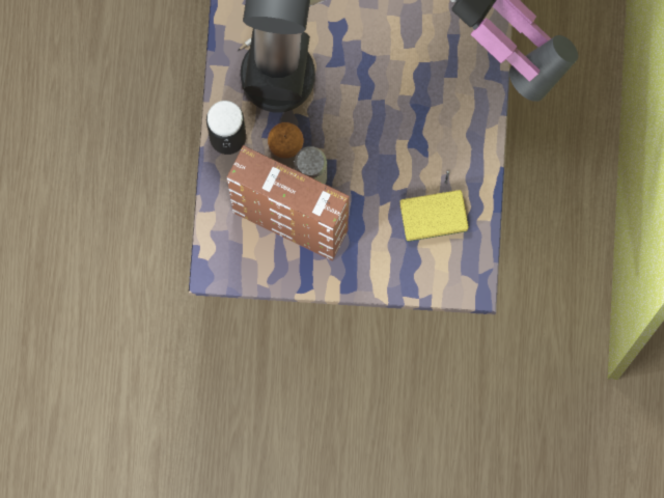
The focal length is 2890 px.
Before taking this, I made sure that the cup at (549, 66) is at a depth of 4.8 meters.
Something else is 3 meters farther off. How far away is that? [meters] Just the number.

7.8

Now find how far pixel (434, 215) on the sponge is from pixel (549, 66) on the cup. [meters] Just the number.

0.5

